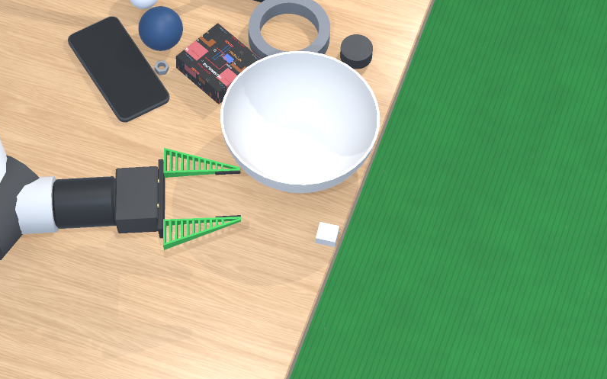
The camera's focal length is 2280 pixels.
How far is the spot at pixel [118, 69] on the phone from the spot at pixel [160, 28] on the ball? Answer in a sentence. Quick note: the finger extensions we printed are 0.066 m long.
The spot at pixel [118, 69] on the phone and the spot at pixel [160, 28] on the ball are 0.08 m apart.
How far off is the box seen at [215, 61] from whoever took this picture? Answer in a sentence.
Seen from the camera, the box seen at [215, 61] lies at a depth of 2.86 m.
